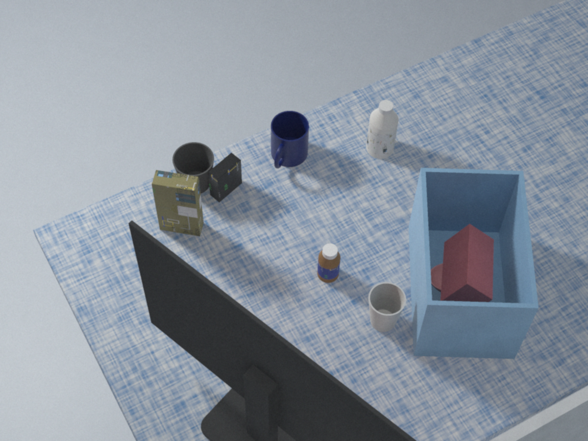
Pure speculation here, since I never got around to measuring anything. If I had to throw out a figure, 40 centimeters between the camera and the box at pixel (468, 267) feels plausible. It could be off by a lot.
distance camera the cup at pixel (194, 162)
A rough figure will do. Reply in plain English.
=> Depth: 224 centimeters.
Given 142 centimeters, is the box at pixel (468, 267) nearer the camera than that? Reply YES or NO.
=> NO
